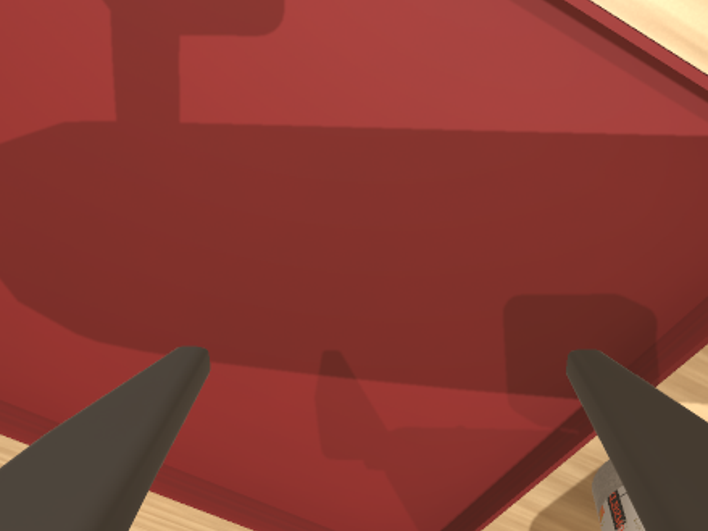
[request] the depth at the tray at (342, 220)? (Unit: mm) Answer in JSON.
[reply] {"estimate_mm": 195}
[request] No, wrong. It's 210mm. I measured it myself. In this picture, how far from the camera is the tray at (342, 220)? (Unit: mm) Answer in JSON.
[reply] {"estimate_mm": 210}
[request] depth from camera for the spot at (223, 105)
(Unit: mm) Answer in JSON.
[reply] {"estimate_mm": 191}
